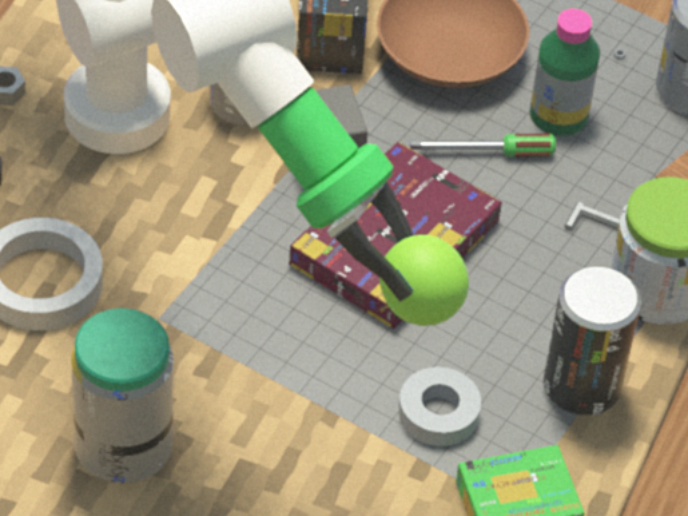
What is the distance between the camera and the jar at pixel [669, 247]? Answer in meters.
2.18 m
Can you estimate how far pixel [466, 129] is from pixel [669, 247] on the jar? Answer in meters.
0.29 m
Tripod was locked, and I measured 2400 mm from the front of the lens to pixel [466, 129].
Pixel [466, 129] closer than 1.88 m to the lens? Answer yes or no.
no
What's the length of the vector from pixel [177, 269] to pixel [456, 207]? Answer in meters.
0.25 m
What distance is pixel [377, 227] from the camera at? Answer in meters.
2.28 m
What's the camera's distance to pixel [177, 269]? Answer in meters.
2.27 m
